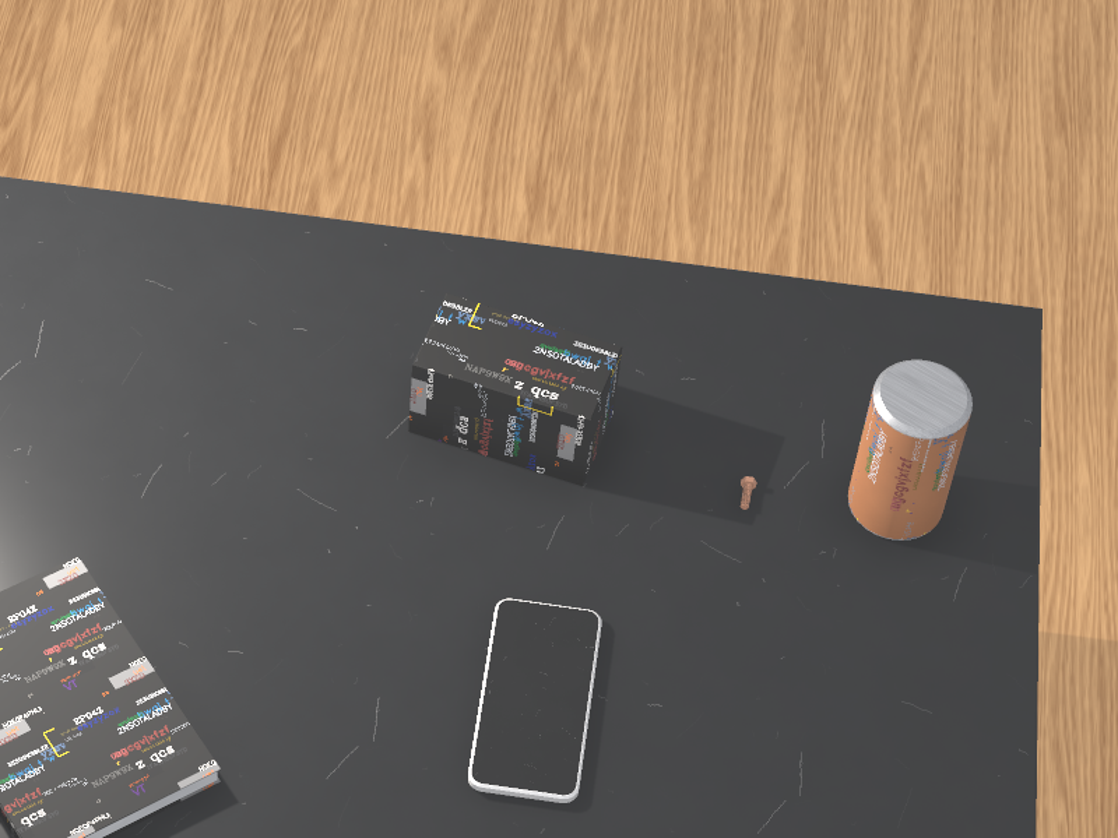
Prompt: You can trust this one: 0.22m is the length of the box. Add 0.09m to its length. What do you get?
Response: Going by the figure you gave, it's 0.31m.

